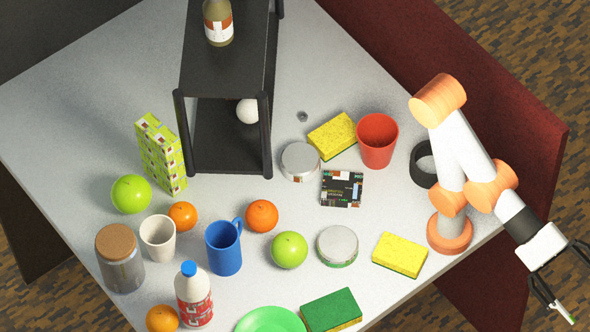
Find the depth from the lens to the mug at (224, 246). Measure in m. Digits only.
2.9

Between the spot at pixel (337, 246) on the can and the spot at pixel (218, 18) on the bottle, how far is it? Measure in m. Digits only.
0.52

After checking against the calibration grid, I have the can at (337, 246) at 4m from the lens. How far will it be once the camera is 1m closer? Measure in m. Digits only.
3

